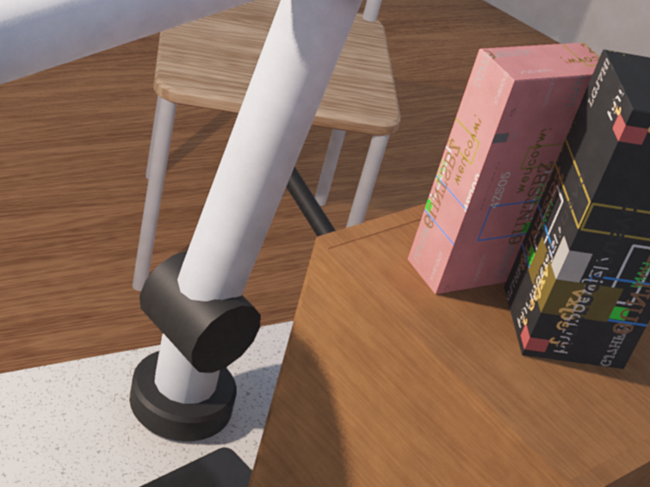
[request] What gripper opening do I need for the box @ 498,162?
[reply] 71 mm
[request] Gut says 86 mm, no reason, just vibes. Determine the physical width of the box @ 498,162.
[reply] 71 mm
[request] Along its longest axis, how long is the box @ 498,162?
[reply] 178 mm
